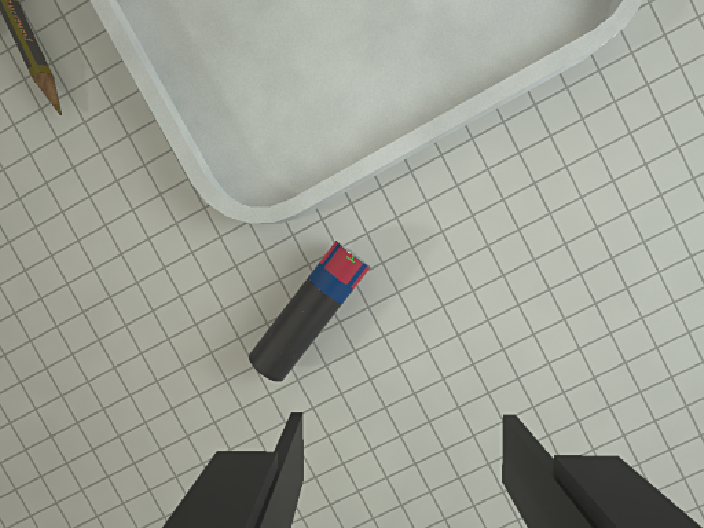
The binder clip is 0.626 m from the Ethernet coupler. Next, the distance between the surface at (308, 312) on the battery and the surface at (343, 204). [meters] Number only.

0.057

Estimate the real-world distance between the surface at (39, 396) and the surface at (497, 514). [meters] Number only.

0.249

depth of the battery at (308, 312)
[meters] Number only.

0.176

